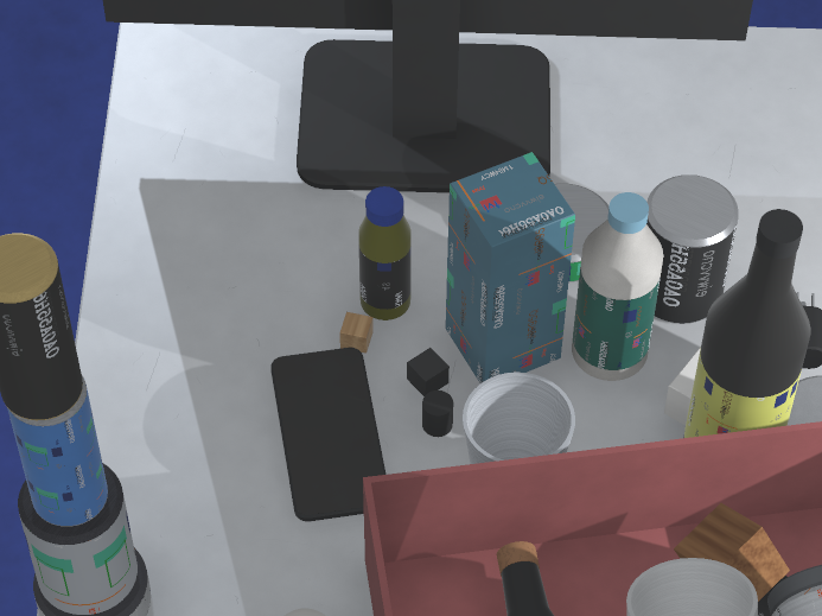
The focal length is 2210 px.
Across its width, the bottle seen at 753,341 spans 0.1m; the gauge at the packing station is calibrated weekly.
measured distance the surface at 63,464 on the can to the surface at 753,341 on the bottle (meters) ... 0.67
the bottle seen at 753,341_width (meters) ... 0.1
